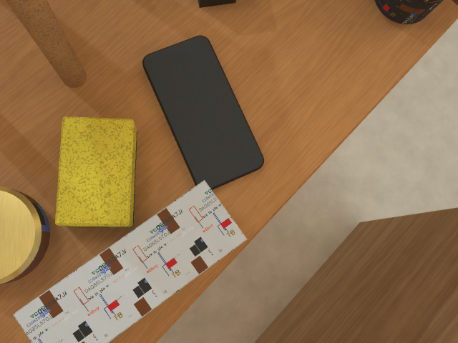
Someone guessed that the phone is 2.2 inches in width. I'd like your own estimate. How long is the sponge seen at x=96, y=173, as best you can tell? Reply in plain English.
3.8 inches or so.
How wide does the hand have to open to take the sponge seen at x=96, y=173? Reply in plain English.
Something like 2.6 inches.
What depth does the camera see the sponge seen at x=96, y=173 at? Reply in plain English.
That's 15.7 inches.
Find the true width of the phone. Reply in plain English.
Roughly 2.8 inches.
